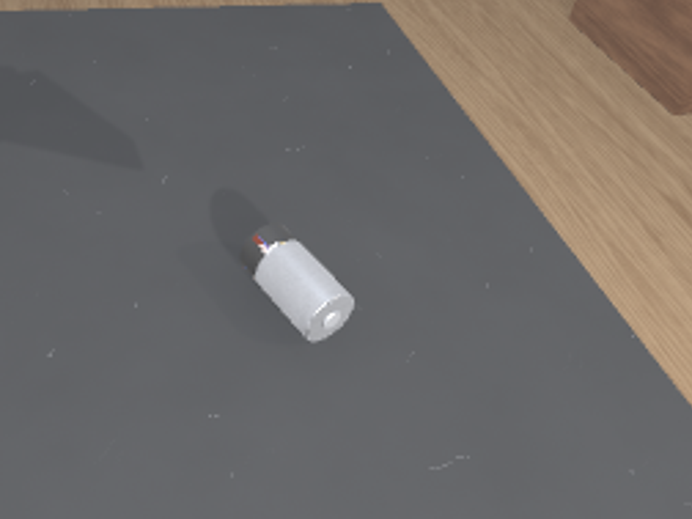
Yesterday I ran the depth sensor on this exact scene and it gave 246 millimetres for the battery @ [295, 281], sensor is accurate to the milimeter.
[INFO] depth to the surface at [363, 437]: 232 millimetres
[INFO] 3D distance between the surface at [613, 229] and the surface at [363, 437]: 1074 millimetres
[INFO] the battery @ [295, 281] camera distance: 246 millimetres
